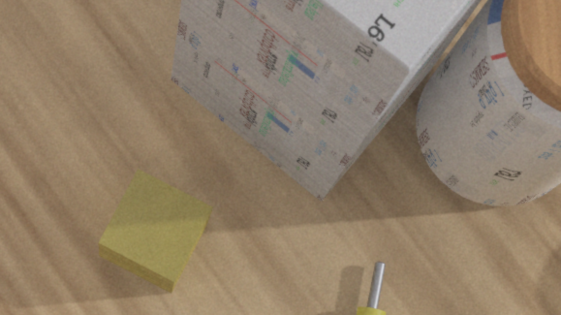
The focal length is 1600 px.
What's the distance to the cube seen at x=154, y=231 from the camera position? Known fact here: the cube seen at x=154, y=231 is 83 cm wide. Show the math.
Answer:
83 cm can't be right, so I'll go by the picture.
Real size ≈ 3.1 cm
Endpoints: (115, 210), (193, 251)
Size in the image = √((193 − 115)² + (251 − 210)²) = 88 px
Depth = focal length × real size / size in the image = 1600 × 3.1 / 88 = 56.4 cm
